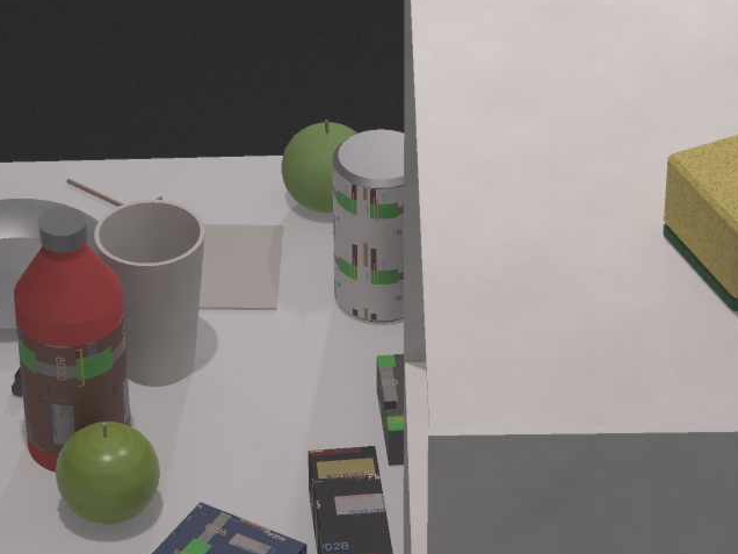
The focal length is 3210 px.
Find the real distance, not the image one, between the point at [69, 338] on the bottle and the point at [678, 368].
3 feet
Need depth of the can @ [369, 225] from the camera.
7 feet
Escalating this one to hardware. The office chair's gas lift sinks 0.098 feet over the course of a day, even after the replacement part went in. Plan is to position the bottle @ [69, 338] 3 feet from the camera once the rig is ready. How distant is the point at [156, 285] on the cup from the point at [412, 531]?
2 feet
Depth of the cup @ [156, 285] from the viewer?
7 feet
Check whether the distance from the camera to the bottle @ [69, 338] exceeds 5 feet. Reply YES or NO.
YES
